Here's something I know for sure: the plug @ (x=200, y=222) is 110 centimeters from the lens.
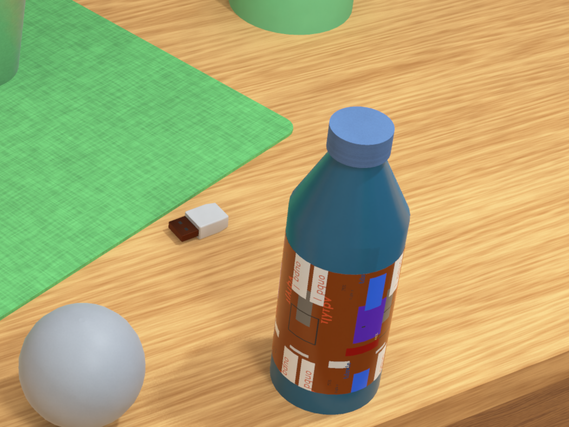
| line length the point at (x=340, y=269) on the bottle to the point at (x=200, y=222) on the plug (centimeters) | 23.7 |
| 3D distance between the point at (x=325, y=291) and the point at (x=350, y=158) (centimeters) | 9.6 |
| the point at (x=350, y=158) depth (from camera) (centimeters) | 85.8 |
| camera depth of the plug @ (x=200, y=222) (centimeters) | 110 |
